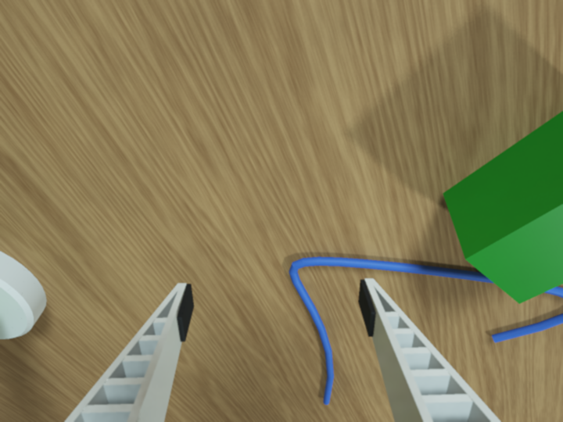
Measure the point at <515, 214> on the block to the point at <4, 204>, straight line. 0.28 m
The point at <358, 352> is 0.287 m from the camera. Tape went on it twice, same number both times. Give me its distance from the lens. 0.287 m
